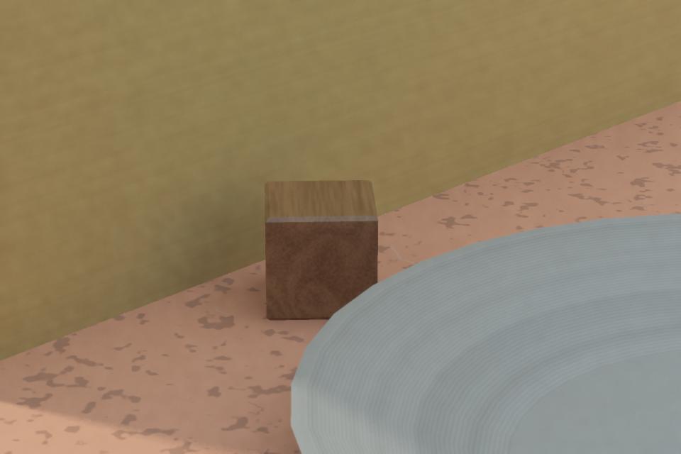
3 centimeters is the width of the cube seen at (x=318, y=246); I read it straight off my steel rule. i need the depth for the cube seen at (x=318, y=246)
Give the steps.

Real size ≈ 3.0 cm, as given
Opposite edges: (265, 250), (377, 249)
Size in pixels = √((377 - 265)² + (250 - 249)²) = 112 px
Focal length ≈ 1920 px
Distance = focal length × real size / size in pixels = 1920 × 3.0 / 112 = 51.4 cm
